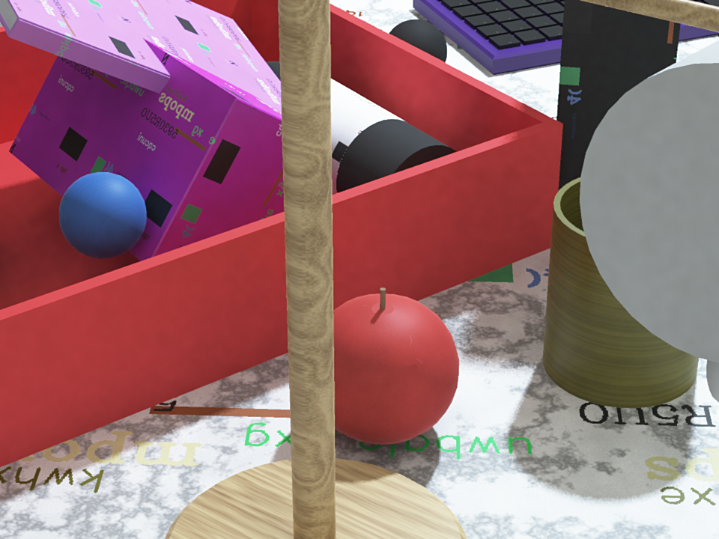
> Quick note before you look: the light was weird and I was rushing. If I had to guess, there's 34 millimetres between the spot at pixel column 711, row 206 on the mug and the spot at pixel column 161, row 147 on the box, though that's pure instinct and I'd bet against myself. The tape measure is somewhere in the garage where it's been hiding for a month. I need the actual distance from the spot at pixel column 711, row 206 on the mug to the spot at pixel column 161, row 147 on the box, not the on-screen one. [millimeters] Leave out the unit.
402
